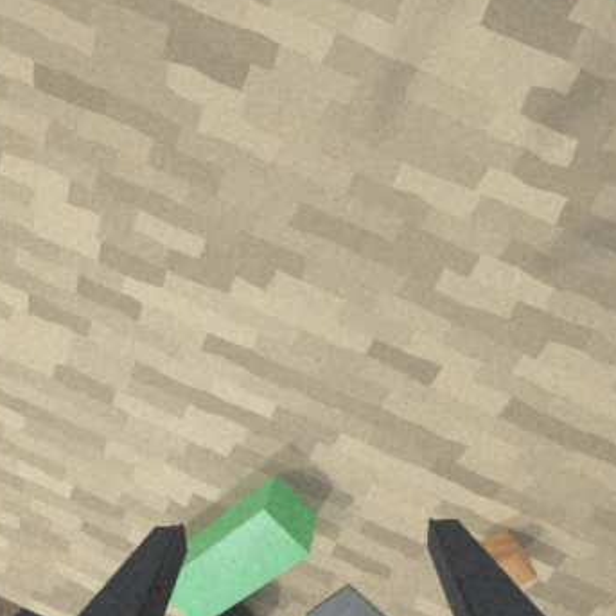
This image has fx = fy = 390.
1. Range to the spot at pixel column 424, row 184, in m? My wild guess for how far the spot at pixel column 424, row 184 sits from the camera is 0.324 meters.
0.24 meters
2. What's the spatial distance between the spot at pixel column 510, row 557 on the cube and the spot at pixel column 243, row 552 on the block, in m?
0.187 meters
